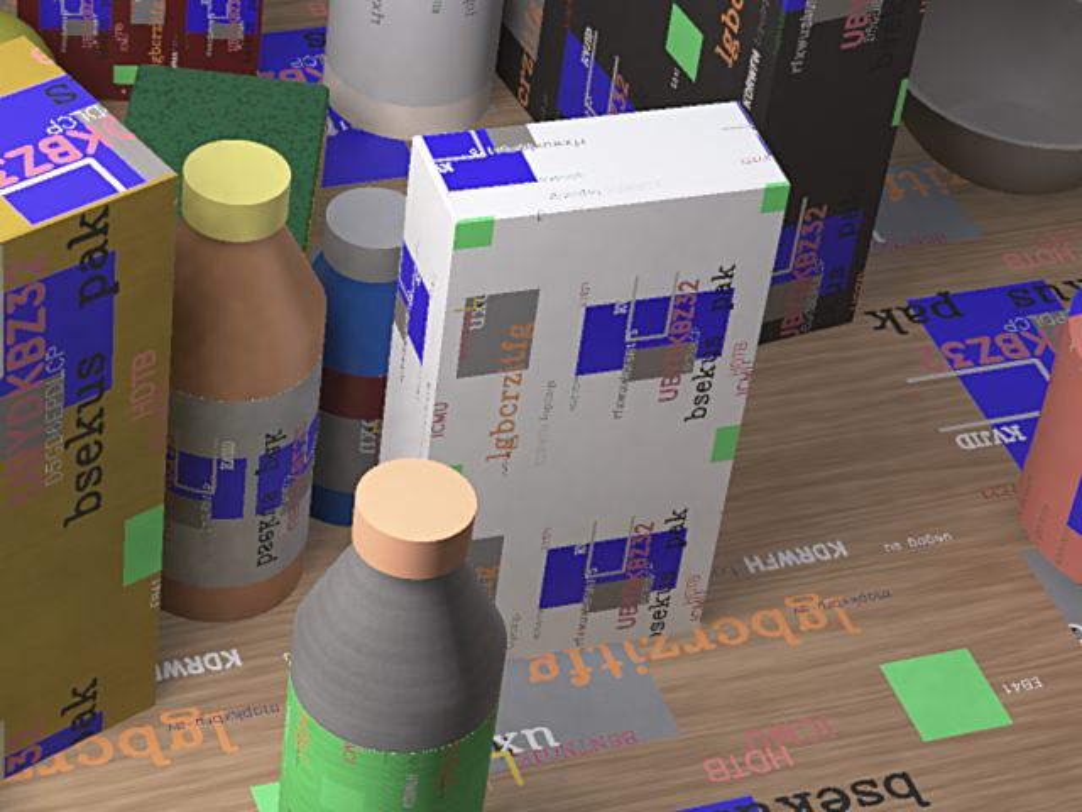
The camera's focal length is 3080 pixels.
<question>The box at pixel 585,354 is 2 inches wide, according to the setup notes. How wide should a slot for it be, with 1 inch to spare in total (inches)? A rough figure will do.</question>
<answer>That would be 3 inches.</answer>
